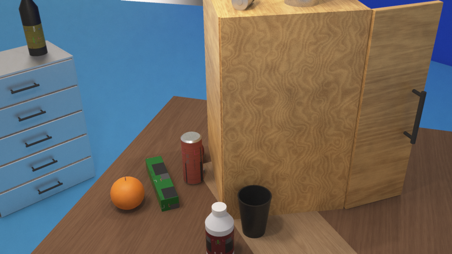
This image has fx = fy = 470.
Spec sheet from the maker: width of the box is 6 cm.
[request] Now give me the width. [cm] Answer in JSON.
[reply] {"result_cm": 6}
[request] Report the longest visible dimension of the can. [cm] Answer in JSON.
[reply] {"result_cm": 17.6}
